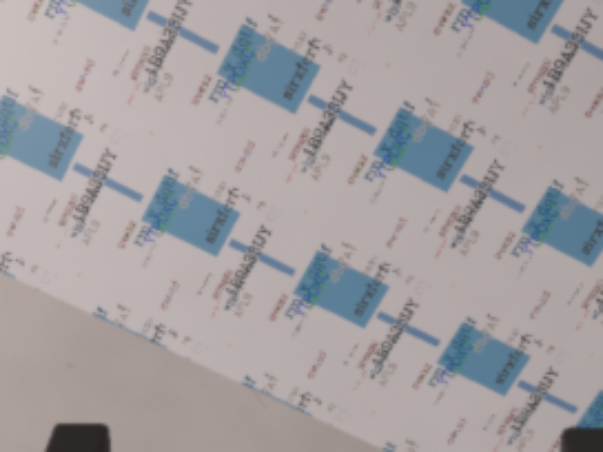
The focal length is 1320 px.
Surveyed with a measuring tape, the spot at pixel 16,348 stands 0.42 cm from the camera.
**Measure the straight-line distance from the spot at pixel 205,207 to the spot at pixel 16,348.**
About 0.078 m, straight-line.

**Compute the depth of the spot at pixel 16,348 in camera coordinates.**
It looks closer to 0.42 m, so I'd double-check that 0.42 cm.

